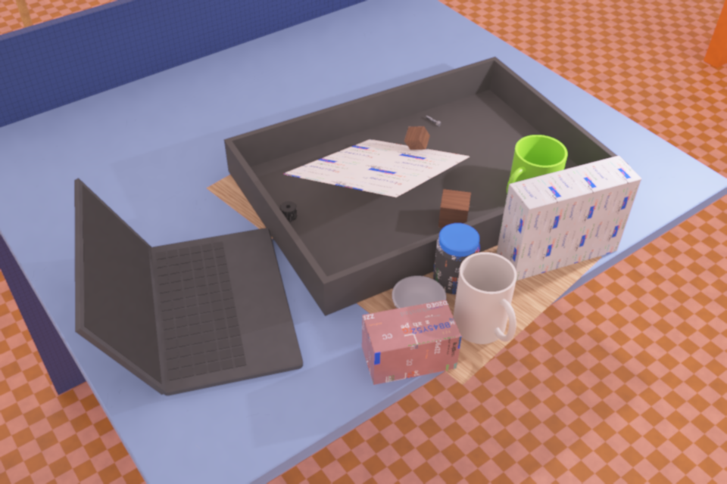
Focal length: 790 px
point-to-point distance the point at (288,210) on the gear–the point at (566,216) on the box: 0.47 m
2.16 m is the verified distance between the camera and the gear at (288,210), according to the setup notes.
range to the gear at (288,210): 2.16 m
